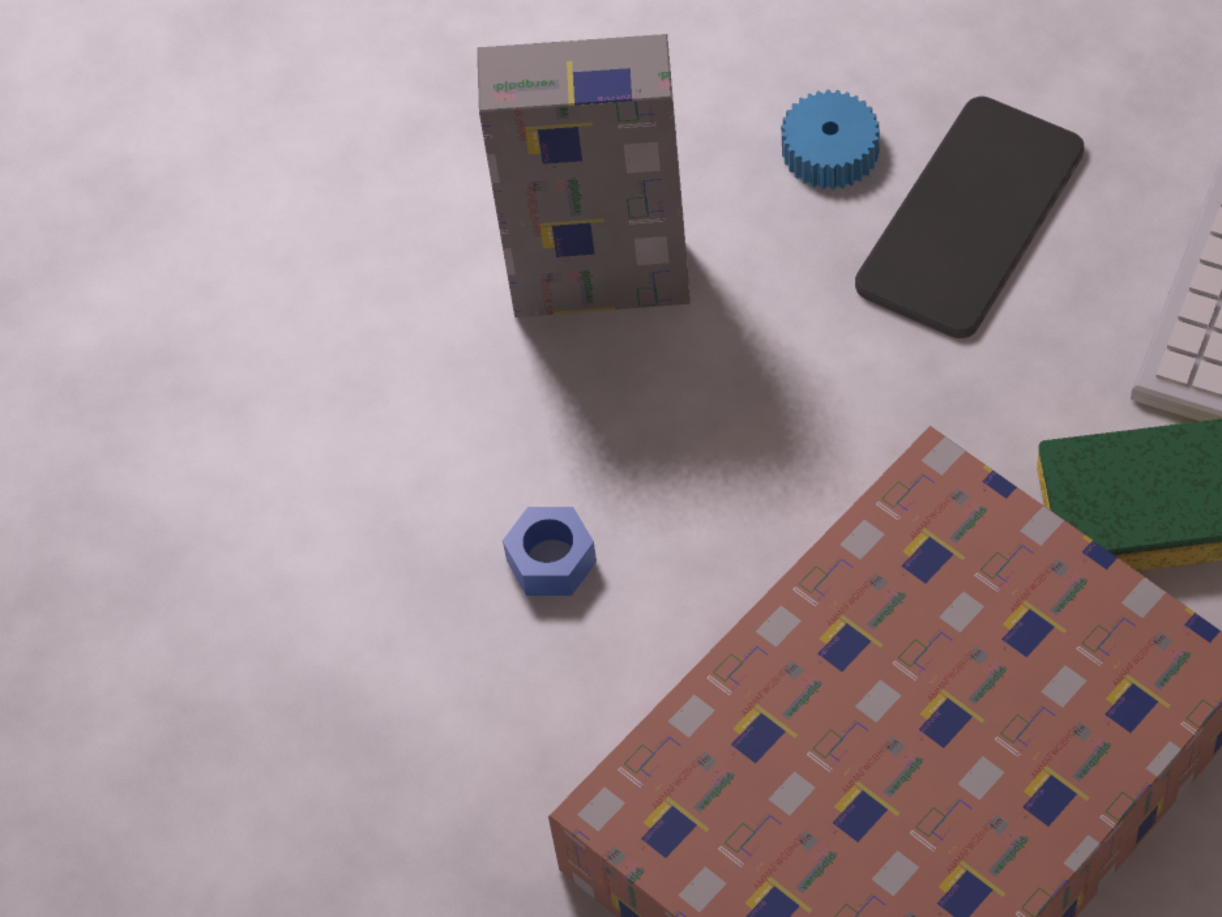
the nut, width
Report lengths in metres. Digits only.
0.04
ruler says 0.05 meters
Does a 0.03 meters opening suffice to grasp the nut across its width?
No
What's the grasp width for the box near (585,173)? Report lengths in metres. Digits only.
0.1
